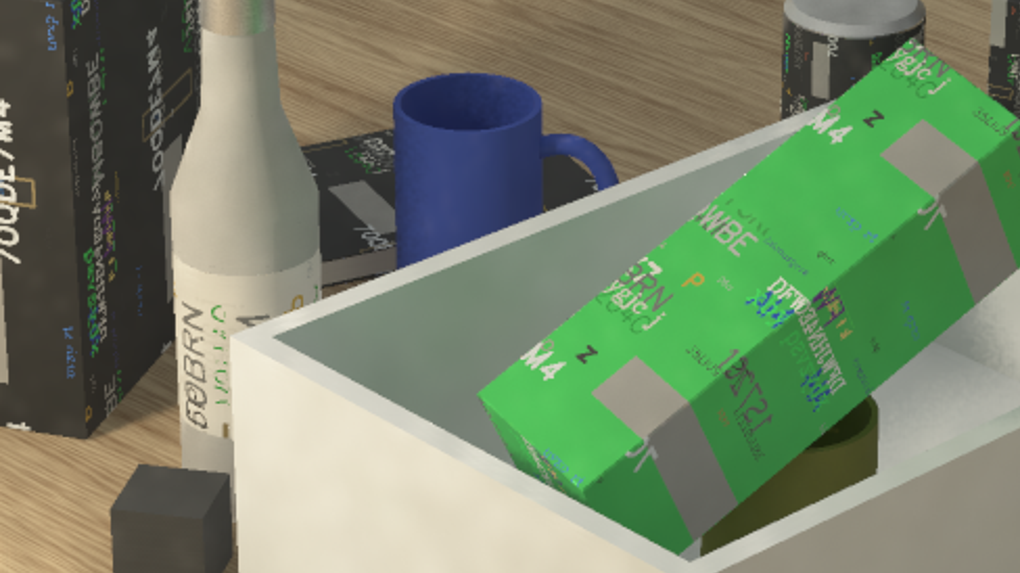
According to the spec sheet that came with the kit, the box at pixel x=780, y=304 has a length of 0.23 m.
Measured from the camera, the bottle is 1.78 m away.
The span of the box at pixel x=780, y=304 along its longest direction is 0.23 m.
